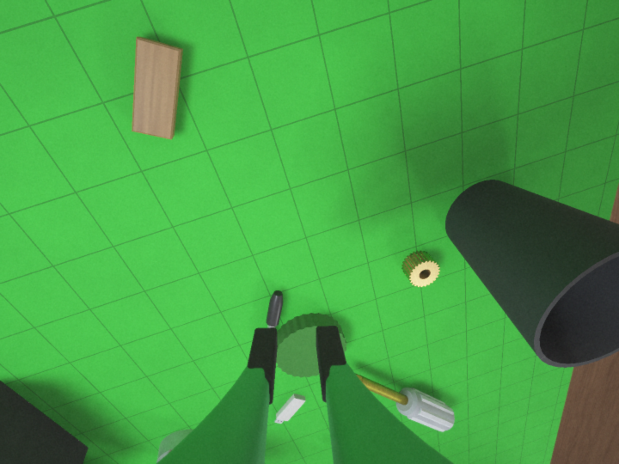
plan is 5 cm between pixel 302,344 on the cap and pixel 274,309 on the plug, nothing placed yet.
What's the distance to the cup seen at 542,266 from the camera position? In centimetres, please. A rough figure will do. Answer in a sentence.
The cup seen at 542,266 is at a depth of 17 cm.
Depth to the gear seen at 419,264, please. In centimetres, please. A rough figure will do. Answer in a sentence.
The scene depth at the gear seen at 419,264 is 25 cm.
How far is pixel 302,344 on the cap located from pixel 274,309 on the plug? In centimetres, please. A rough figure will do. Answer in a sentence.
The vector from pixel 302,344 on the cap to pixel 274,309 on the plug has a length of 4 cm.
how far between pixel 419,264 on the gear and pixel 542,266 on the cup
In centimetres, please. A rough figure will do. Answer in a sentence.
The distance from pixel 419,264 on the gear to pixel 542,266 on the cup is 9 cm.
